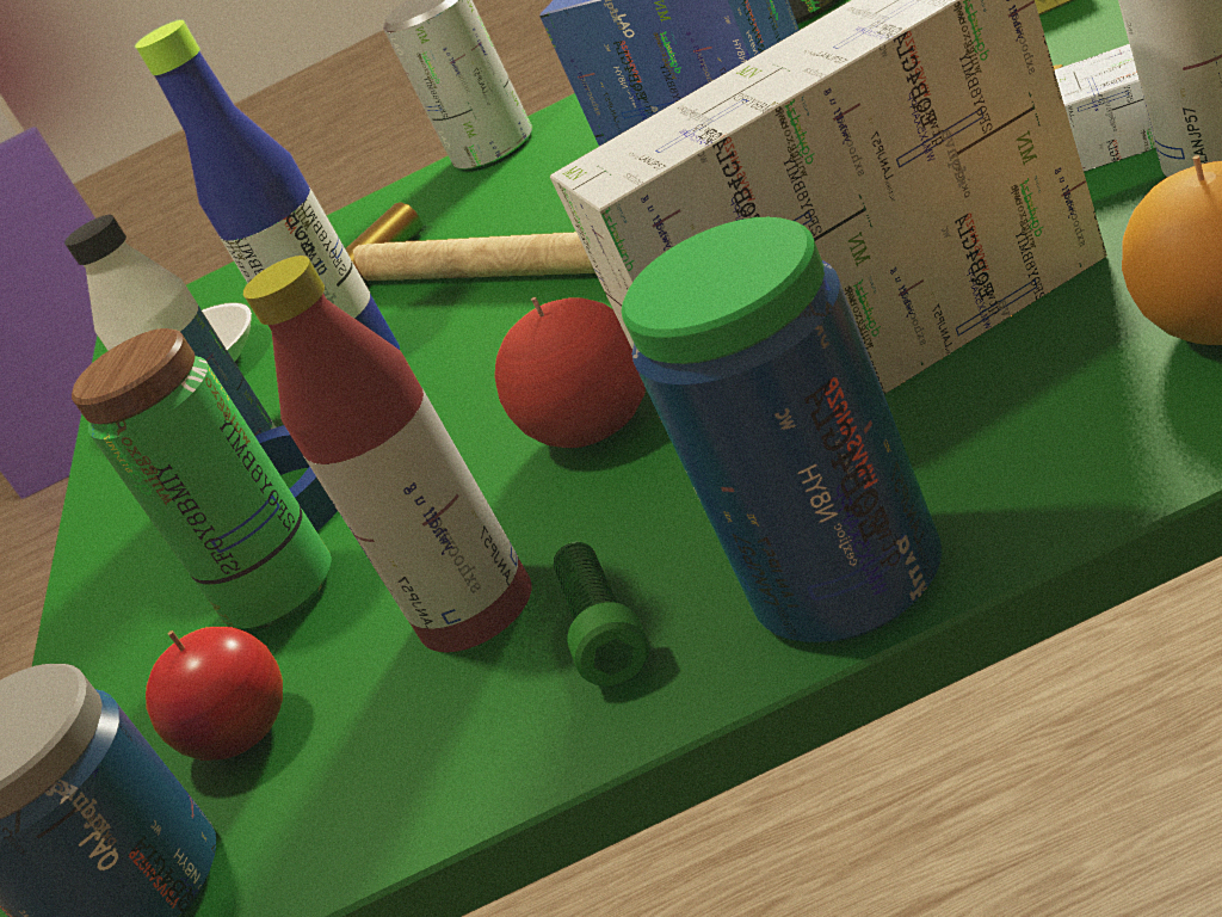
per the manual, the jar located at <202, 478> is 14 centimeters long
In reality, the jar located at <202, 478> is 6 centimeters wide.
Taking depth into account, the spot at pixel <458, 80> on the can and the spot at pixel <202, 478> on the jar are 45 centimeters apart.
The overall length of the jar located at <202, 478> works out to 14 centimeters.
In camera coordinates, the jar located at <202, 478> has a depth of 69 centimeters.
